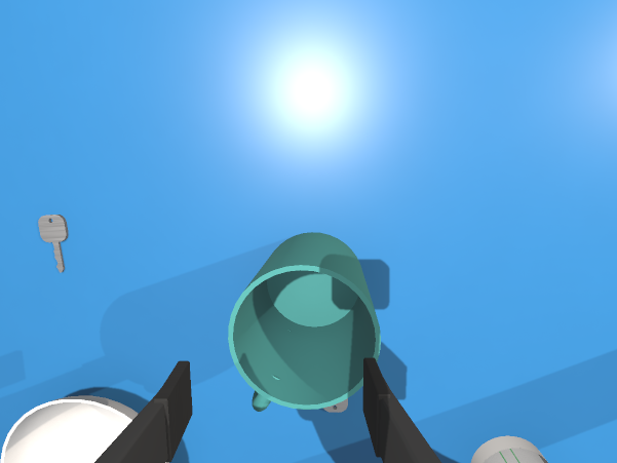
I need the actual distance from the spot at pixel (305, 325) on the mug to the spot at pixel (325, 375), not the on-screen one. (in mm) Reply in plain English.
Around 84 millimeters, point to point.
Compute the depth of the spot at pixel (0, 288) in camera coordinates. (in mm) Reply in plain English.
Roughly 342 millimeters.
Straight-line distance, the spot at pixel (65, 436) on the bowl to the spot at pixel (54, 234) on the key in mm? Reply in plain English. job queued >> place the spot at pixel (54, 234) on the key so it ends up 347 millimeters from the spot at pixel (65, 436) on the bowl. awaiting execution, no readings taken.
approx 203 millimeters
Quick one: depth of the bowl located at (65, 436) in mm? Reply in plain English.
That's 356 millimeters.
